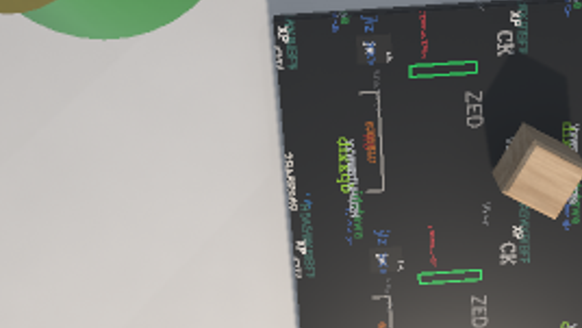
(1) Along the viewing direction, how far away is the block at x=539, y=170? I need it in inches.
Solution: 13
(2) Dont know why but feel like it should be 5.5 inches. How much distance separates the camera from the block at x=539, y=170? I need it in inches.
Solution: 13
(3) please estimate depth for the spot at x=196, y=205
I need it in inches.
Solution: 14.8
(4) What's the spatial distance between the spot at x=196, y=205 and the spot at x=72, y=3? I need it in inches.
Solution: 7.9
